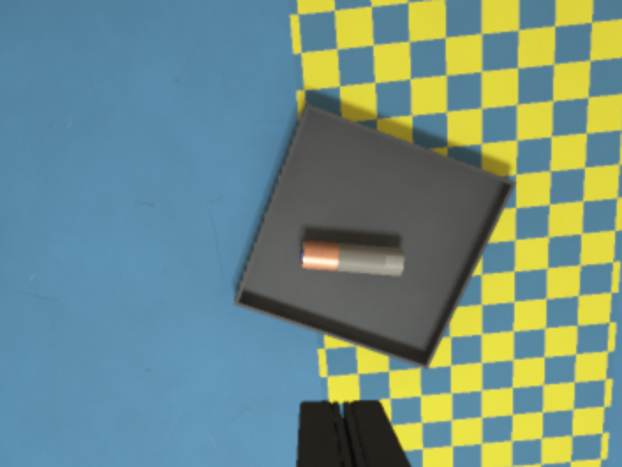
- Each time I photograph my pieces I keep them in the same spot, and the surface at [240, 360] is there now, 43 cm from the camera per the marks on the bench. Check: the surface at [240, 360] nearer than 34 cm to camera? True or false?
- false
